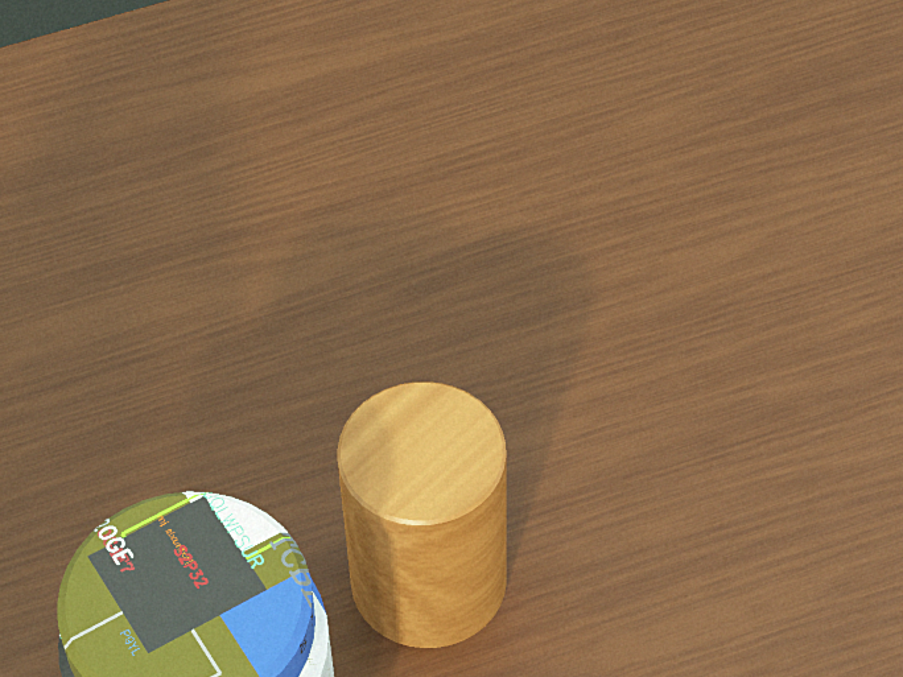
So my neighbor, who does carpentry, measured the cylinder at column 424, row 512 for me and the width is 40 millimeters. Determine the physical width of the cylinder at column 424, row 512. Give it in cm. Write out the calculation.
True span = 4.0 cm (as stated)
So the width is 4.0 cm.
